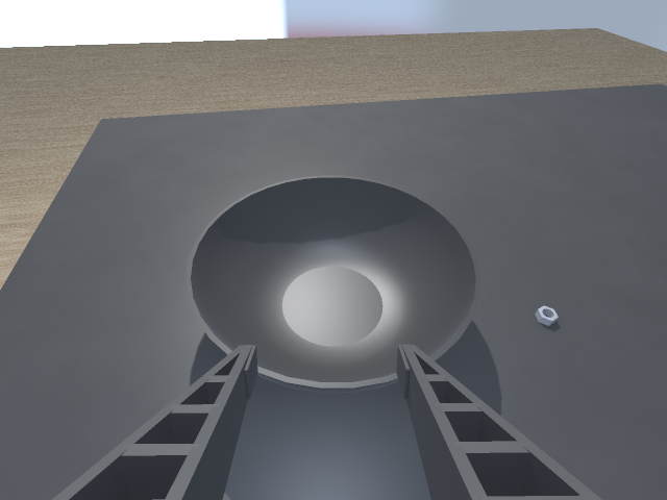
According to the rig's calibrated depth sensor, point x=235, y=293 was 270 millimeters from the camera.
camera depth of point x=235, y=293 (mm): 270
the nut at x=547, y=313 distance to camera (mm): 285
